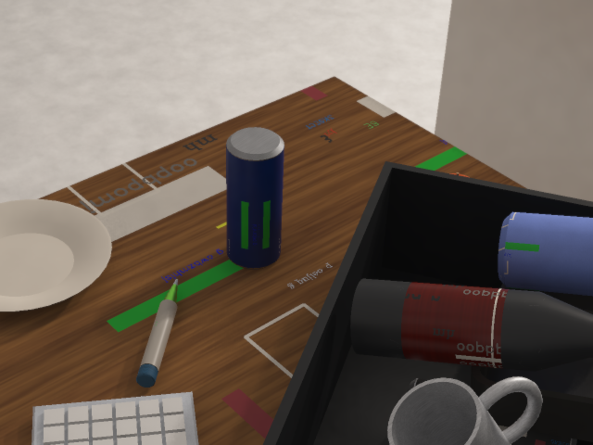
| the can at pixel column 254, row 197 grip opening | 2 inches |
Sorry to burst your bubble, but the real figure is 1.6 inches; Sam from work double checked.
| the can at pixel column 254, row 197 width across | 1.6 inches |
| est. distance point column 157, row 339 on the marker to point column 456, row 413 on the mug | 9.5 inches |
